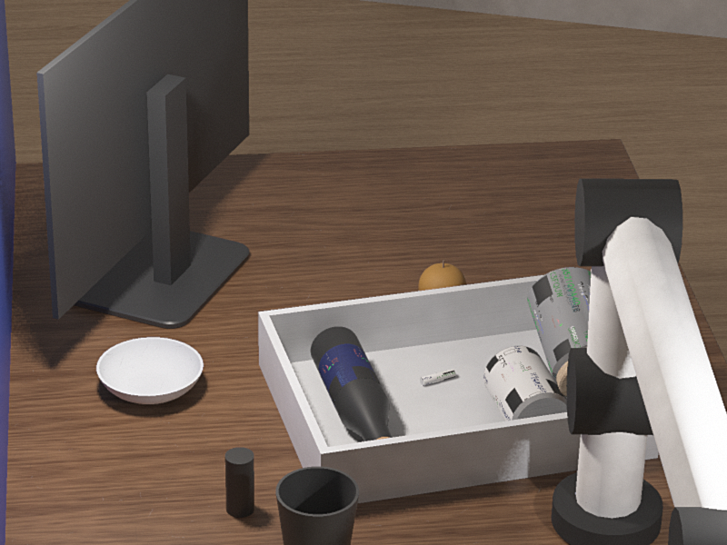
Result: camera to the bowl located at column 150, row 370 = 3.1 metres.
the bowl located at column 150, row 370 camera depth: 3.1 metres
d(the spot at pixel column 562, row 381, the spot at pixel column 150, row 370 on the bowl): 0.6 metres
